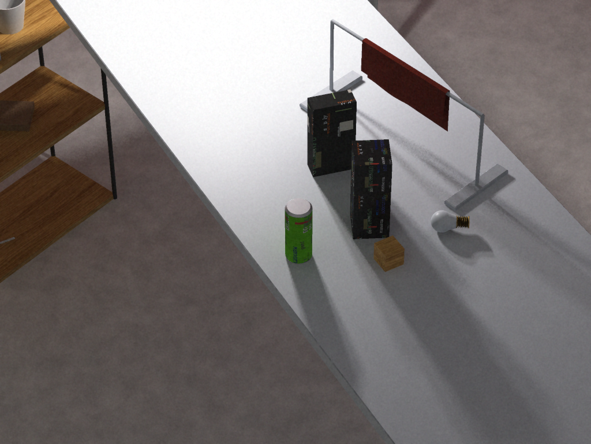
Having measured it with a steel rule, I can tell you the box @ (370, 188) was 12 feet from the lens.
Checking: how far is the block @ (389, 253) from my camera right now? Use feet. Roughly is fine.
12 feet
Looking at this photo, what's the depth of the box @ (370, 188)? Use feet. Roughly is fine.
12 feet
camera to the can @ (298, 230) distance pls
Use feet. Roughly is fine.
12 feet
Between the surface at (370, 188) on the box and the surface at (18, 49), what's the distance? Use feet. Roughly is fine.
4 feet
